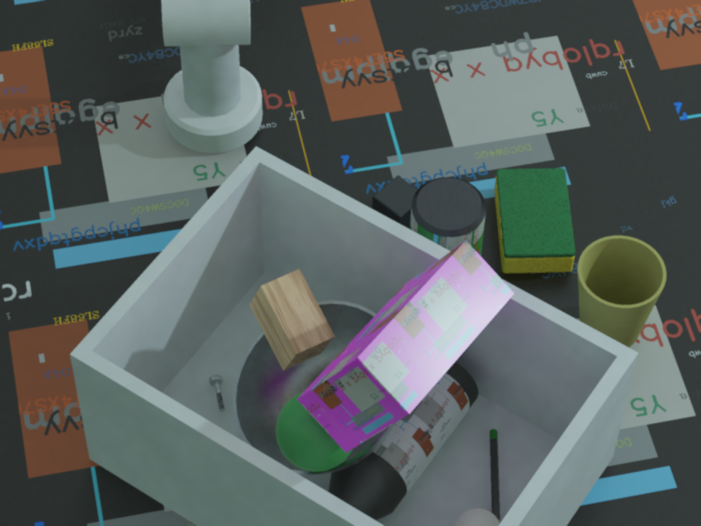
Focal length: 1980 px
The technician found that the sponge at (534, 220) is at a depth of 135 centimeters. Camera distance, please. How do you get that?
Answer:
Distance from the camera = 135.0 cm, as given
There's nothing to calculate: the depth is 135.0 cm.
